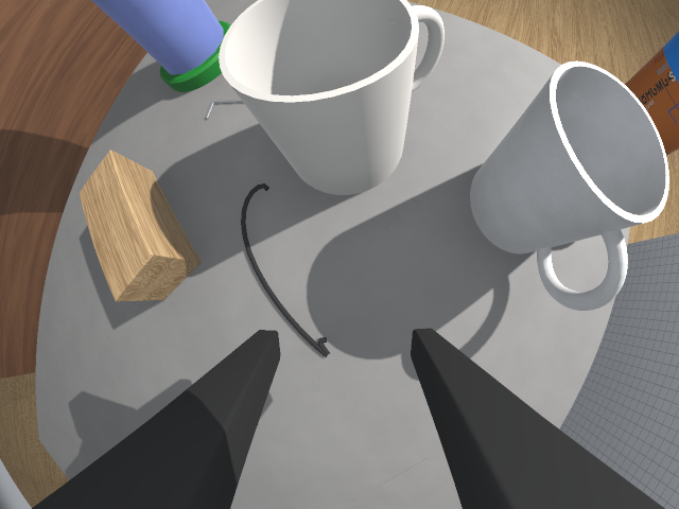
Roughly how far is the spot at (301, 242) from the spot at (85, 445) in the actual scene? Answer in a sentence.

The vector from the spot at (301, 242) to the spot at (85, 445) has a length of 40 cm.

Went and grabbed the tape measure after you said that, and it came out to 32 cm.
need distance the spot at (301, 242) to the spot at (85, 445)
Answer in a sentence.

Measured in 3D, the distance from the spot at (301, 242) to the spot at (85, 445) is 32 cm.

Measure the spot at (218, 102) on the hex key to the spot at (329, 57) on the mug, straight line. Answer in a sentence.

The spot at (218, 102) on the hex key and the spot at (329, 57) on the mug are 9.7 cm apart.

